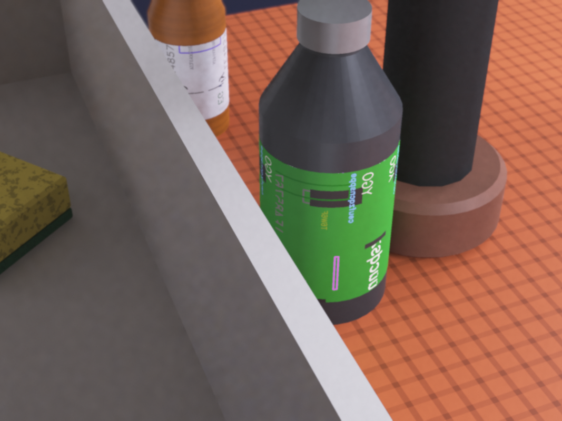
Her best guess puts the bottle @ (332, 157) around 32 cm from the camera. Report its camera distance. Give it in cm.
Approximately 37 cm.

